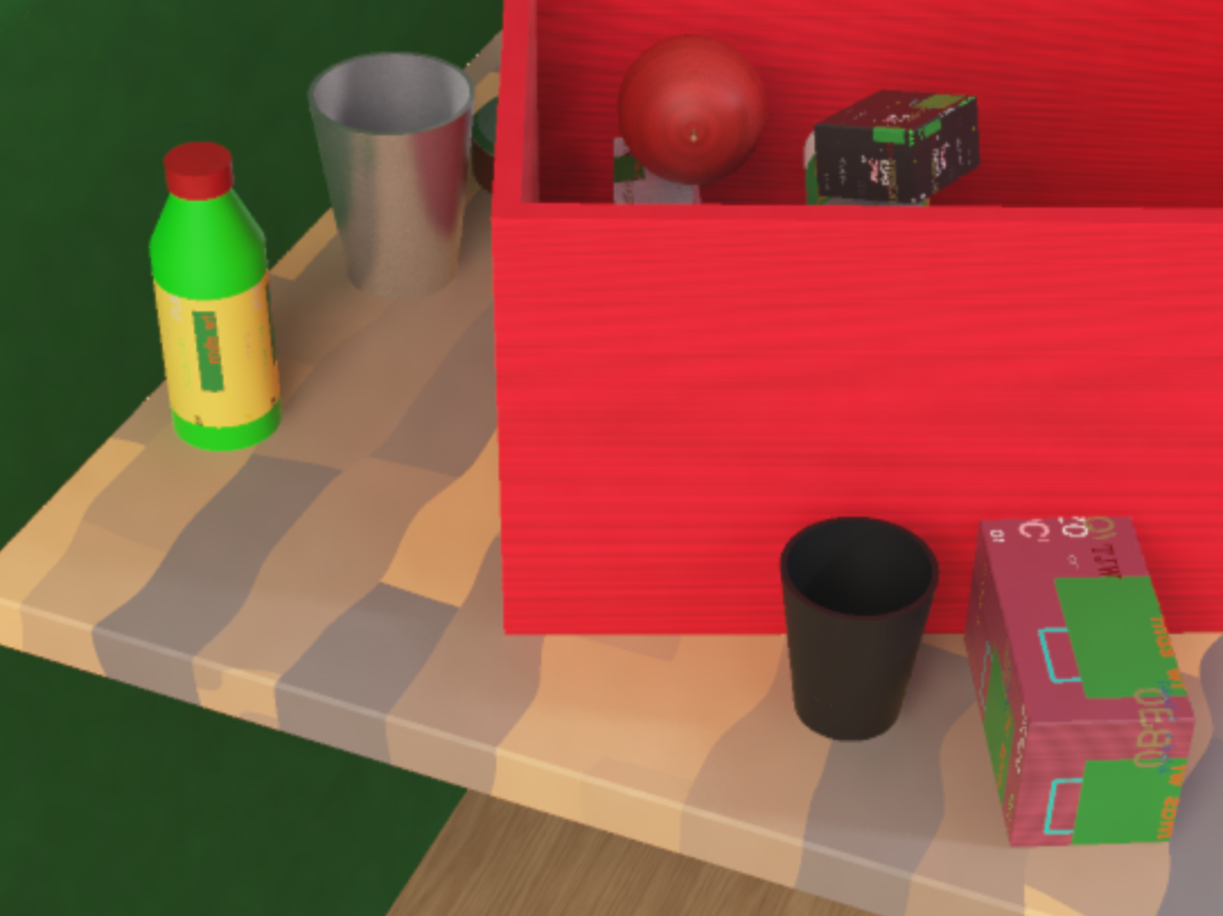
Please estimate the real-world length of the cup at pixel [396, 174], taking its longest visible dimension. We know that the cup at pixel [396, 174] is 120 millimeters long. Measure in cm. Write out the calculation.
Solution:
True size = 12.0 cm (your figure)
There's nothing to calculate: the length is 12.0 cm.
